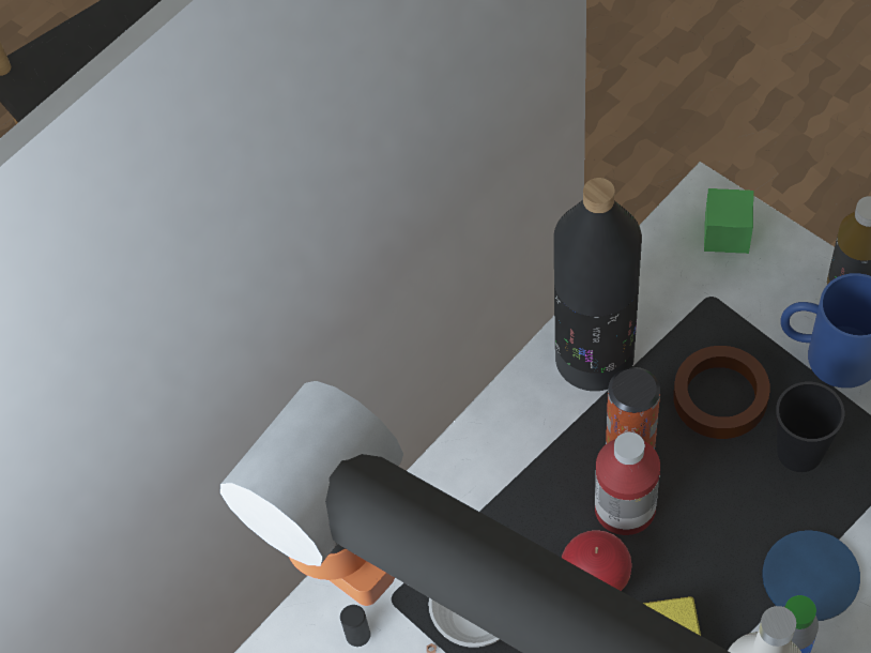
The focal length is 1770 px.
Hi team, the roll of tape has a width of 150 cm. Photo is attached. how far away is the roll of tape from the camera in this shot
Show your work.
150 cm can't be right, so I'll go by the picture.
True span ≈ 10.2 cm
Edges: (674, 384), (767, 399)
Span in pixels = sqrt((767 - 674)^2 + (399 - 384)^2) = 94 px
Distance from the camera = focal length * true span / span in pixels = 1770 * 10.2 / 94 = 192.1 cm
